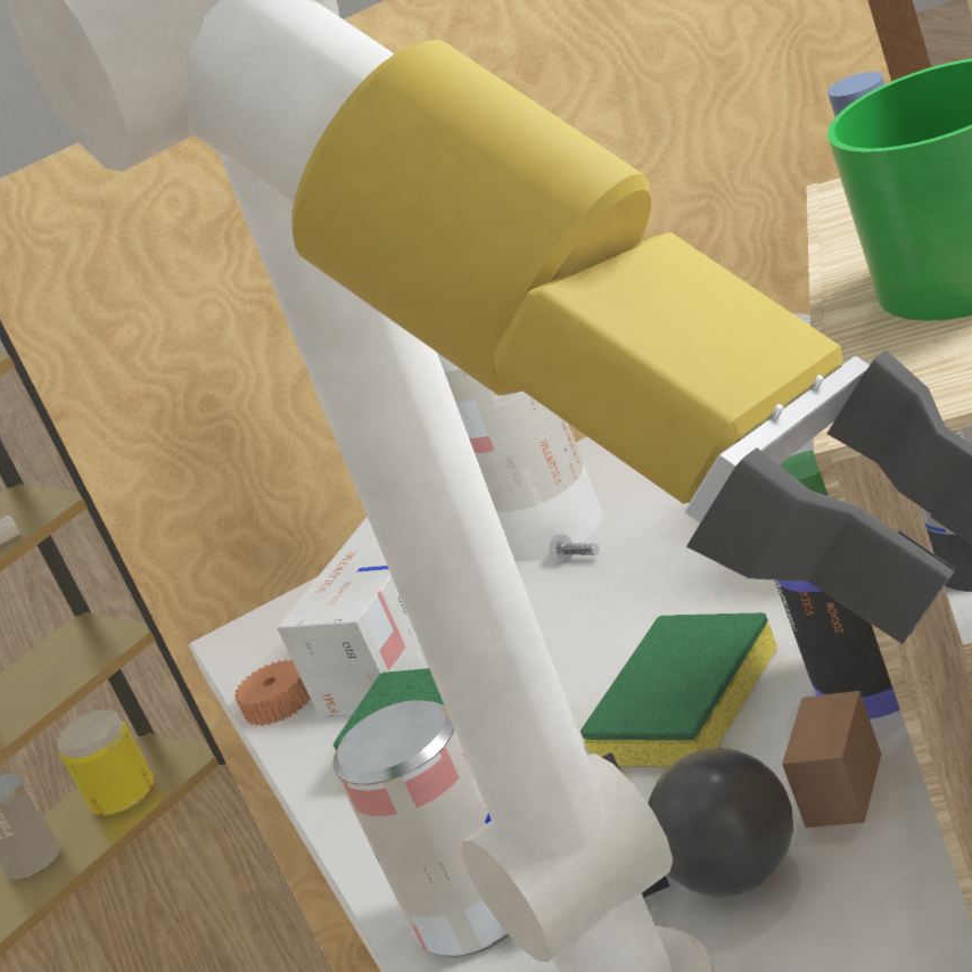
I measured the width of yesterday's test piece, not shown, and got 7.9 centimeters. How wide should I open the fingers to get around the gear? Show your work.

Depth ≈ 138.9 cm
Edges: (240, 708), (301, 679)
Size in the image = √((301 - 240)² + (708 - 679)²) = 68 px
Focal length ≈ 2150 px
Actual size = depth · size in the image / focal length = 138.9 · 68 / 2150 = 4.4 cm
